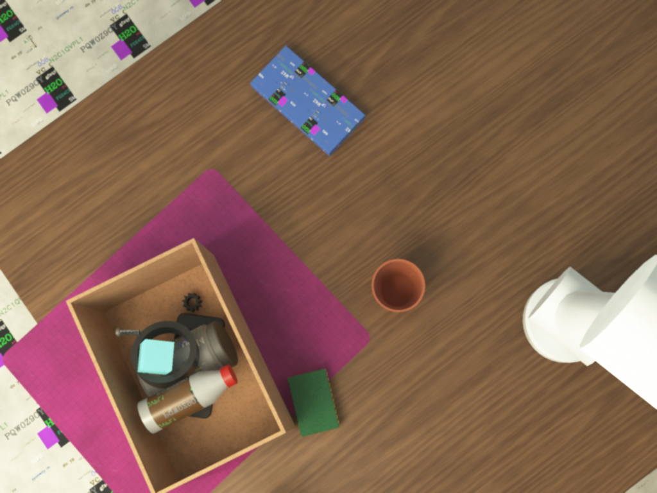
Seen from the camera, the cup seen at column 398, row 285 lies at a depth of 1.48 m.
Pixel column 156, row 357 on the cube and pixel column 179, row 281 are 0.2 m apart.
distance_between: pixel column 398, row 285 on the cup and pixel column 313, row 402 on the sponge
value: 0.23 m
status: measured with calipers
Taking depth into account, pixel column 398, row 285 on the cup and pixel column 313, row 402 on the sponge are 0.23 m apart.
